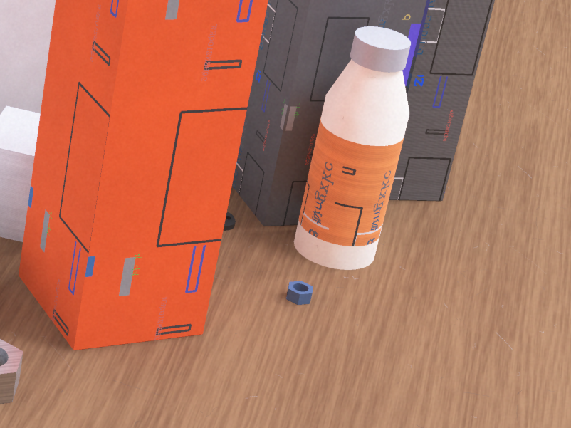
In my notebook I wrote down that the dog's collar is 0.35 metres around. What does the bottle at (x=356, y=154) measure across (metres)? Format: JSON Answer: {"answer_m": 0.05}
